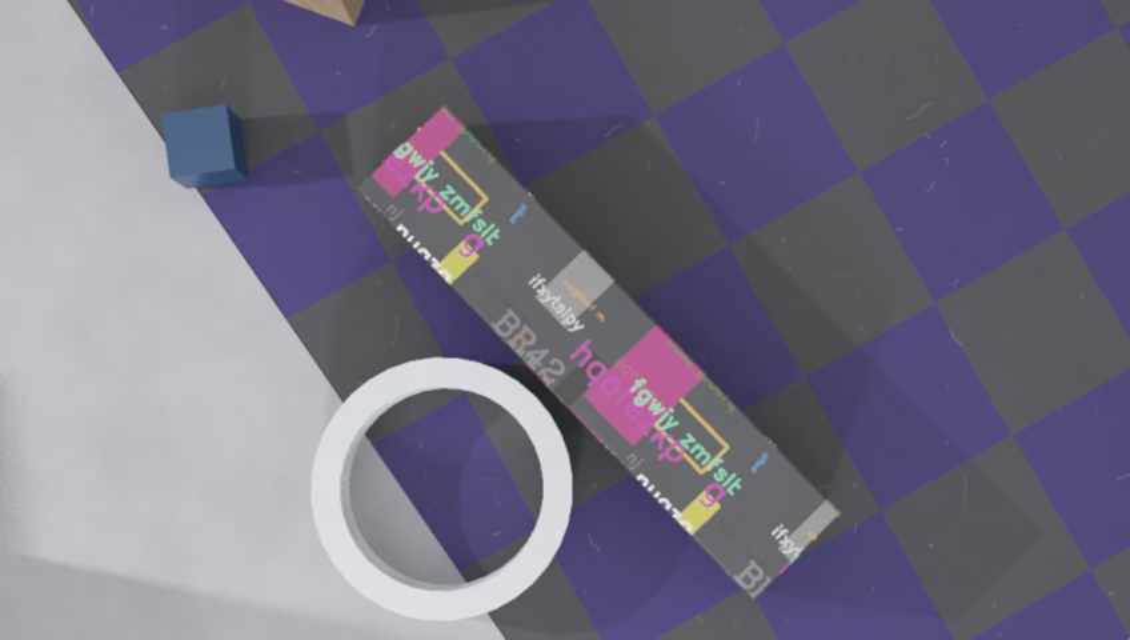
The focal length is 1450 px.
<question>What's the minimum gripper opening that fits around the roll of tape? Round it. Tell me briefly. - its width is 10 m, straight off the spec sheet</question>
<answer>Roughly 10 centimetres. The 10 m figure must have the wrong number or unit.</answer>
